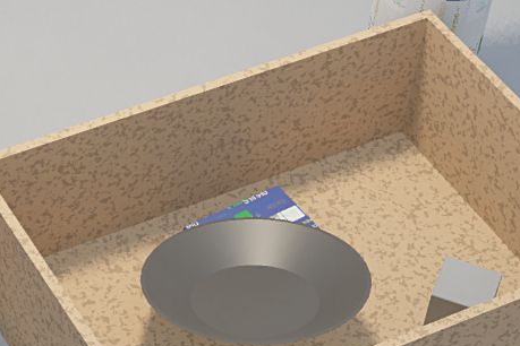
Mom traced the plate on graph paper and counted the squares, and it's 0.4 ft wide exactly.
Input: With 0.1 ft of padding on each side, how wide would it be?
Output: 0.6 ft
